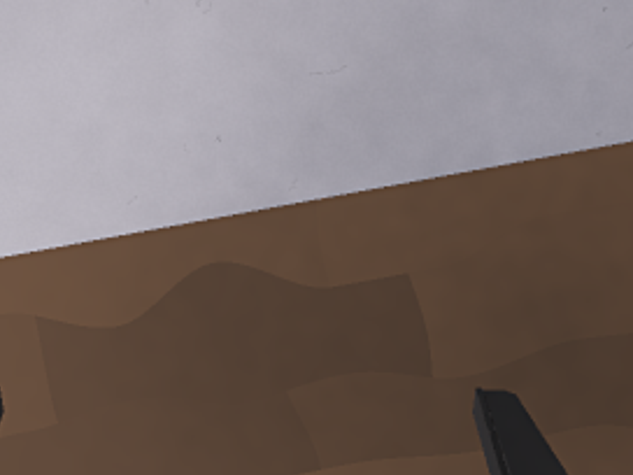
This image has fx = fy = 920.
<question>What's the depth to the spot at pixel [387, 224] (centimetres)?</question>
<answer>approximately 21.2 centimetres</answer>
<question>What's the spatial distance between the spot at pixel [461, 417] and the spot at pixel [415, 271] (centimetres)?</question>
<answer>approximately 3.7 centimetres</answer>
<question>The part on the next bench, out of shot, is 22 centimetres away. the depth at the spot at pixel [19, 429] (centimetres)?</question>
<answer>approximately 22.3 centimetres</answer>
